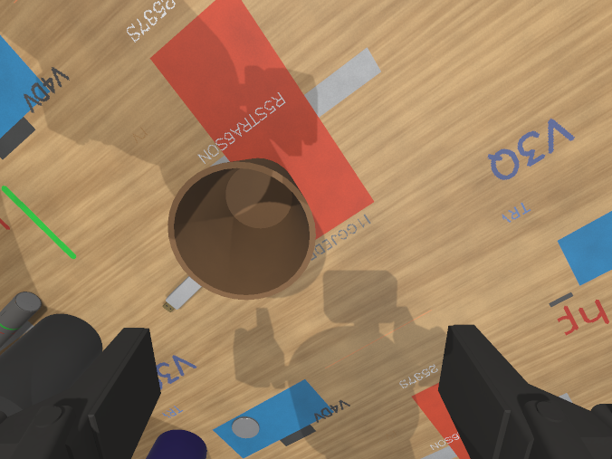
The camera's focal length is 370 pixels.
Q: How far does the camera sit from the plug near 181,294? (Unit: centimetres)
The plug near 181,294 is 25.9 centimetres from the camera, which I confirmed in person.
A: That's 25.9 centimetres.
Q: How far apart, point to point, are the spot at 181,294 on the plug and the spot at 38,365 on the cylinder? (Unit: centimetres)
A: I get 9.4 centimetres.
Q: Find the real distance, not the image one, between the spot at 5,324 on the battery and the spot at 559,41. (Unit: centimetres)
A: It comes to 39.6 centimetres.
